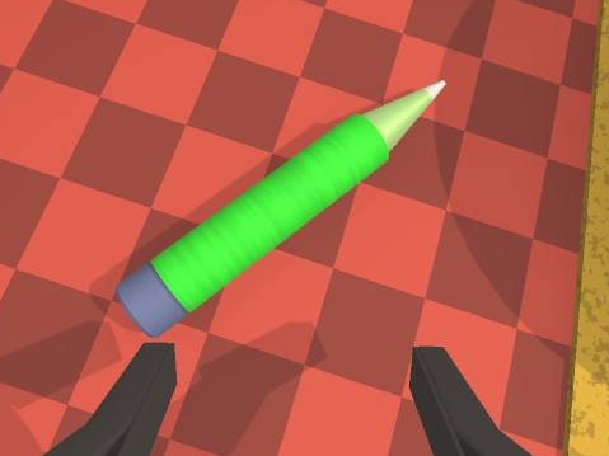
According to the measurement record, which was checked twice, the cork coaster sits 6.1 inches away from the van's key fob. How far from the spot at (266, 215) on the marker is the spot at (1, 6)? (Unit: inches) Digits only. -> 4.5
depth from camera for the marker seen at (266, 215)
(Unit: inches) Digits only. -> 4.8
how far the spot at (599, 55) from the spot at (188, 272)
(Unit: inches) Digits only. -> 6.2
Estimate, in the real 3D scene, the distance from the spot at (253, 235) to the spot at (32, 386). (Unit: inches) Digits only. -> 2.8
